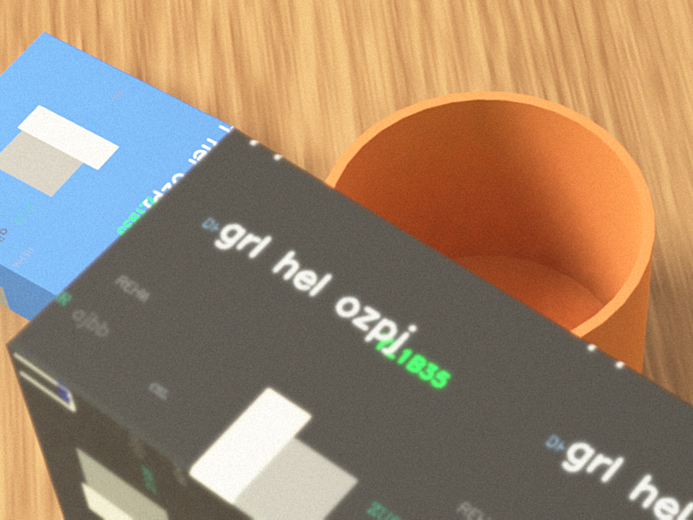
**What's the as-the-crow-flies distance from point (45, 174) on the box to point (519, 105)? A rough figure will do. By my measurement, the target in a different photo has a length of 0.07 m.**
0.15 m

